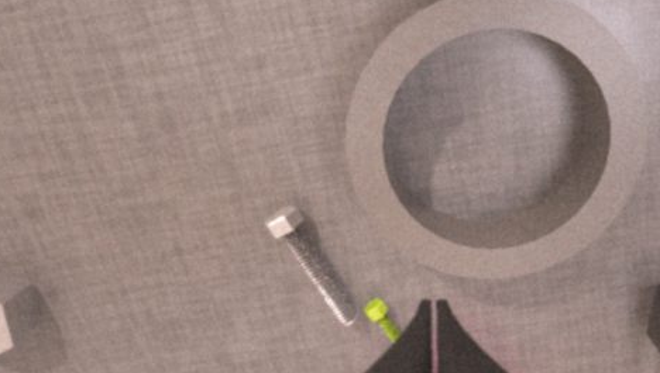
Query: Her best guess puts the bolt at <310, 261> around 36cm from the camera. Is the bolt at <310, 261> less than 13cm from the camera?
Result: Nope.
